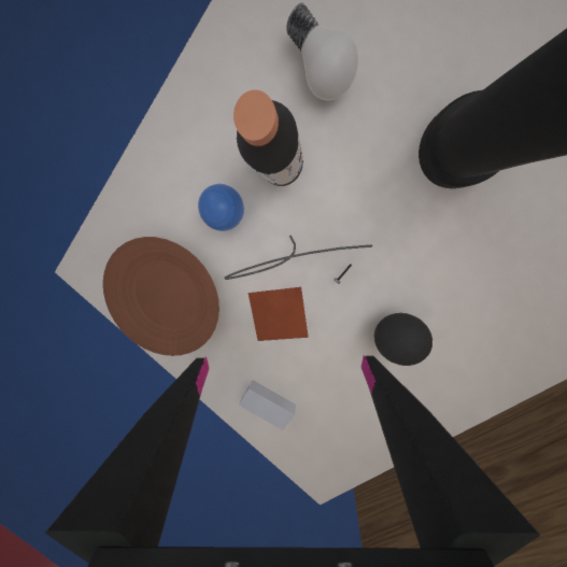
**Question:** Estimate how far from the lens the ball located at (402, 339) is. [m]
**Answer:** 0.271 m.

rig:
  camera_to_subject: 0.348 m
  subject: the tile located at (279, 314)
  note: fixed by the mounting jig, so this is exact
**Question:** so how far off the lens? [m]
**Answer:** 0.348 m.

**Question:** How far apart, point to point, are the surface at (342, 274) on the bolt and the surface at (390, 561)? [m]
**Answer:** 0.268 m.

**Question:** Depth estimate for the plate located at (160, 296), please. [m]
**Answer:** 0.364 m.

